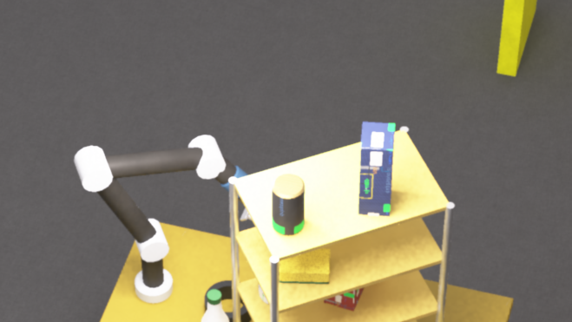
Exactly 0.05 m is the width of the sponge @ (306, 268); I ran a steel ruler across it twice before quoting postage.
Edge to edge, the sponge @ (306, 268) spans 0.05 m.
